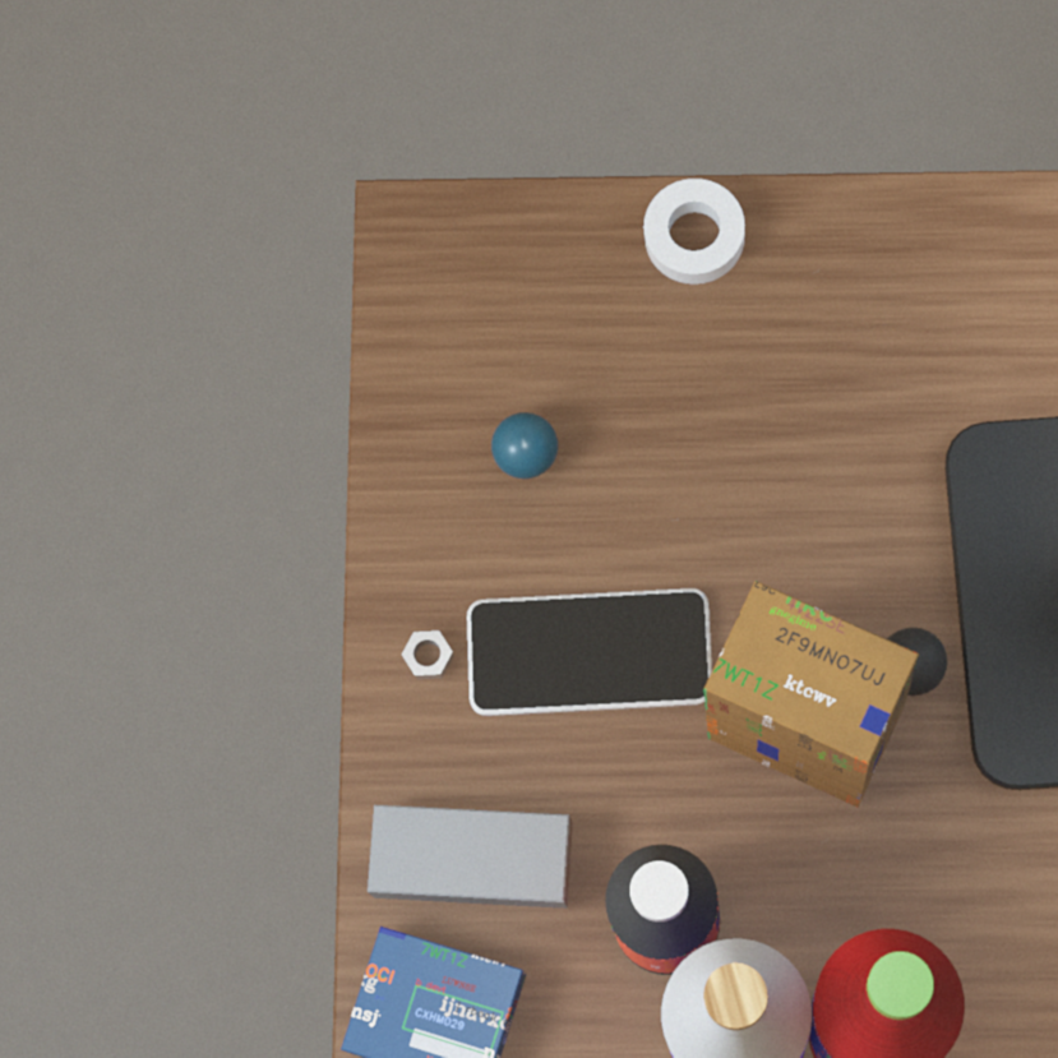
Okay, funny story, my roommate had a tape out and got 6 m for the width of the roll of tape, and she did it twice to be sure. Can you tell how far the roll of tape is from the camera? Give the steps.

6 m can't be right, so I'll go by the picture.
True size ≈ 5.9 cm
Edges: (645, 230), (743, 230)
Size in the image = 743 − 645 = 98 px
Focal length ≈ 2900 px
Distance = focal length × true size / size in the image = 2900 × 5.9 / 98 = 174.6 cm
